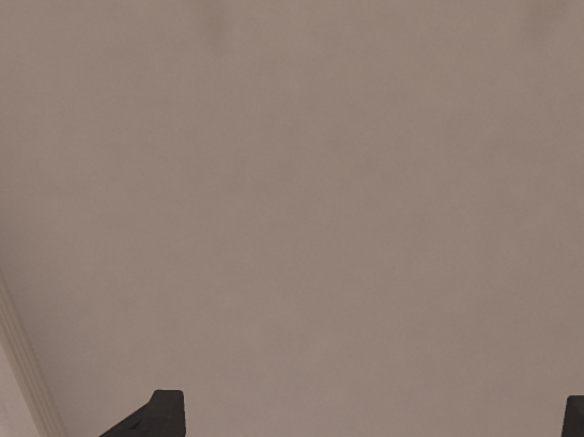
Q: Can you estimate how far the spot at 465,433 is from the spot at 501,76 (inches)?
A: around 4.9 inches
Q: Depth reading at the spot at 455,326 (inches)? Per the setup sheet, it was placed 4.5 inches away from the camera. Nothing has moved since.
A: 4.5 inches
